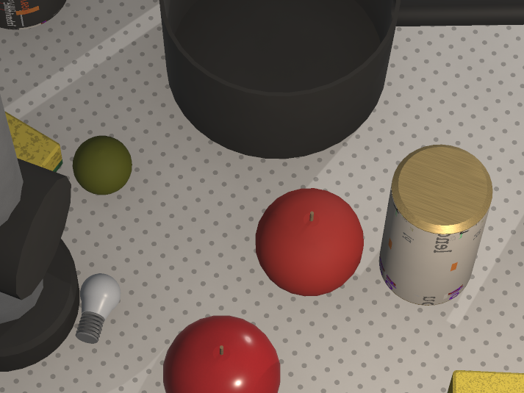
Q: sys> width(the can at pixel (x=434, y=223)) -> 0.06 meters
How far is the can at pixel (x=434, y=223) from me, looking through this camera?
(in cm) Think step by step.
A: Physical size ≈ 6.0 cm (as stated)
Edges: (387, 212), (480, 237)
Size in pixels = √((480 - 387)² + (237 - 212)²) = 96 px
Focal length ≈ 1920 px
Distance from the camera = focal length · physical size / size in pixels = 1920 · 6.0 / 96 = 120.0 cm
